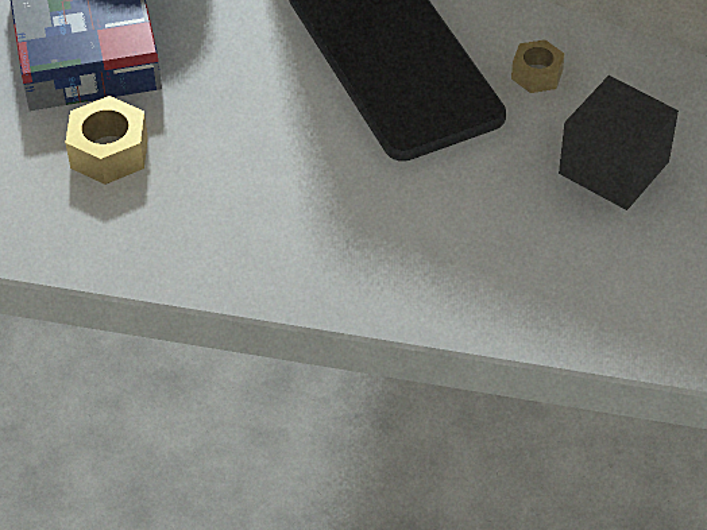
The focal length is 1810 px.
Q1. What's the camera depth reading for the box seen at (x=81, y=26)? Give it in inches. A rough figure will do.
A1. 38in

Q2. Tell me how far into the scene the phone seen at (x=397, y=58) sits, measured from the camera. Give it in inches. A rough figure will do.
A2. 39in

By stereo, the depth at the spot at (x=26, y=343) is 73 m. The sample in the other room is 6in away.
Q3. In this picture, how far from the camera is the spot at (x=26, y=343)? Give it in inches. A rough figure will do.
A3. I think there's been a mix-up: it looks like 73in, not 73 m.

